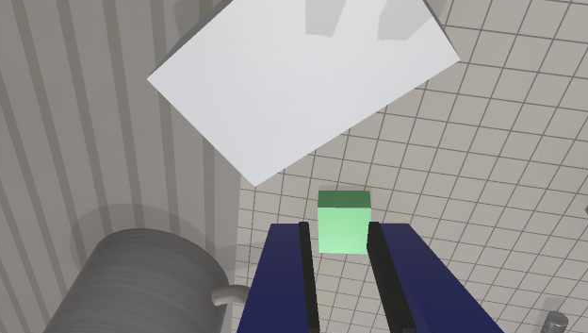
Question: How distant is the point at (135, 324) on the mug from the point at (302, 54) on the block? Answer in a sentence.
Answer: As the crow flies, the point at (302, 54) on the block to the point at (135, 324) on the mug is 147 mm.

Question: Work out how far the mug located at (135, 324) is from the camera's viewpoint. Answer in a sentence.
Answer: The z-distance from the camera to the mug located at (135, 324) is 208 mm.

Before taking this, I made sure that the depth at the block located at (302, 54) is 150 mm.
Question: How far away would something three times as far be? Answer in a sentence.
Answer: That would be 450 mm.

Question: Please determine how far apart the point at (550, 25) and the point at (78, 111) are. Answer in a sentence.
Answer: As the crow flies, the point at (550, 25) to the point at (78, 111) is 208 mm.

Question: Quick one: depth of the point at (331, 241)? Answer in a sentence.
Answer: The camera is separated from the point at (331, 241) by 234 mm.

